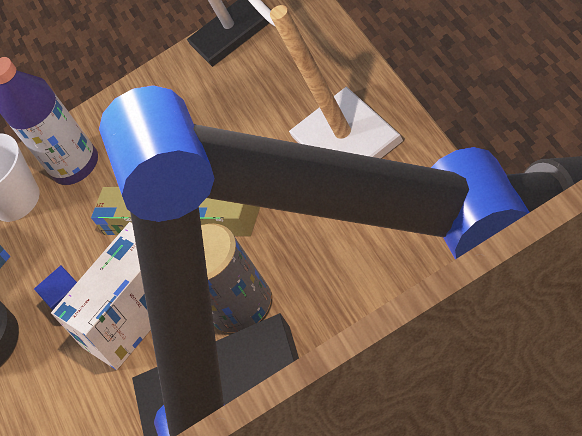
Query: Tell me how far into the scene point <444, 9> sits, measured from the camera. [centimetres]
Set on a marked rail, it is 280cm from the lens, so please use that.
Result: 280
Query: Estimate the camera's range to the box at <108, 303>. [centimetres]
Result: 160.1
